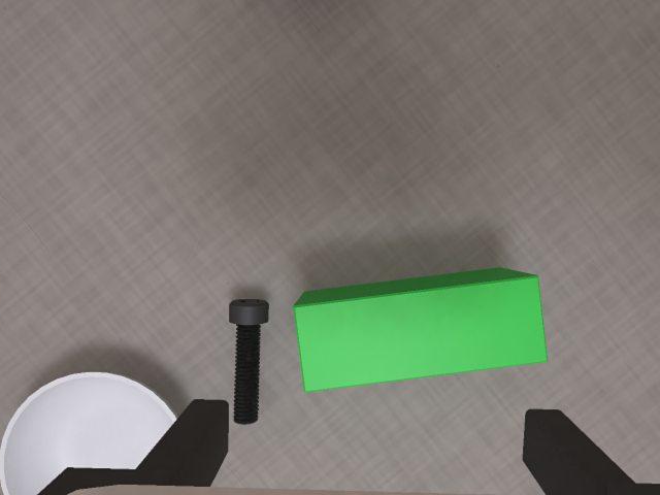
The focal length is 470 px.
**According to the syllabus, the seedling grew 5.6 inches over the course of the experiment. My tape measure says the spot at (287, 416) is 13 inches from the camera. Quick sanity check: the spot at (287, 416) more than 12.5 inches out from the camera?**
yes

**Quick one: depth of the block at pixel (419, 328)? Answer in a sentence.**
The depth is 10.1 inches.

